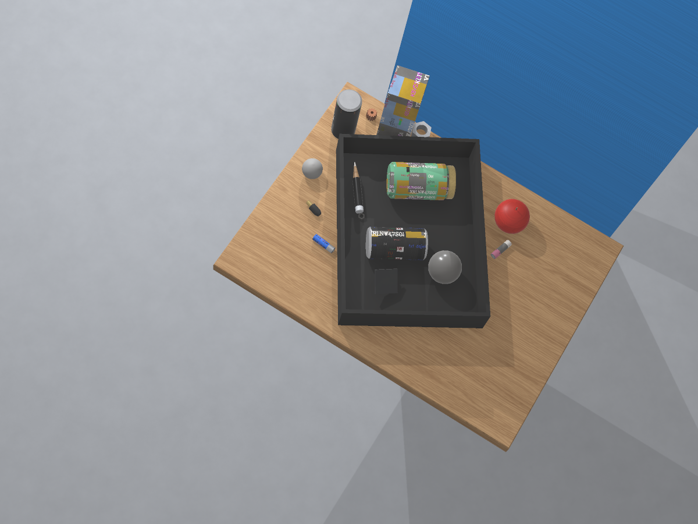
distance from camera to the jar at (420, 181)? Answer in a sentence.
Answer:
It's 2.45 meters away.
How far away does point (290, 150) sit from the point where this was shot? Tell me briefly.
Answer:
Somewhere near 3.26 meters.
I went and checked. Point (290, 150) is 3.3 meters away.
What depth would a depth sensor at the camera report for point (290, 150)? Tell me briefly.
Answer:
3.3 meters from the camera.
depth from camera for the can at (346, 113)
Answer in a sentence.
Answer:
The depth is 2.47 meters.
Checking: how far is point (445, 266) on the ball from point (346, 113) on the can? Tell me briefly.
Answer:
Straight line: 0.39 meters.
